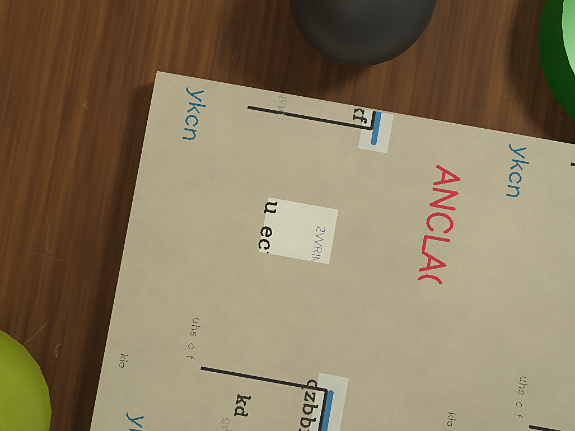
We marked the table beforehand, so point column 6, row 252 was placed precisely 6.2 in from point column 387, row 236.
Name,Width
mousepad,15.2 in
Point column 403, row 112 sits 11.8 in from the camera.
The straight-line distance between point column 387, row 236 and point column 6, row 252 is 6.2 in.
